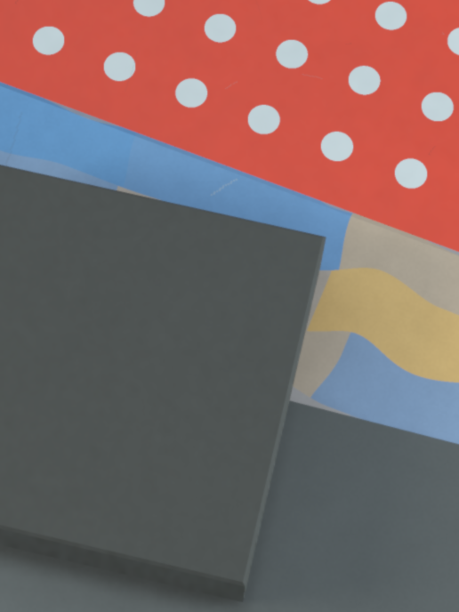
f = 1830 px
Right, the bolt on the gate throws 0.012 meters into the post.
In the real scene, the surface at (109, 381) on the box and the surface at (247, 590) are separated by 0.064 meters, point to point.
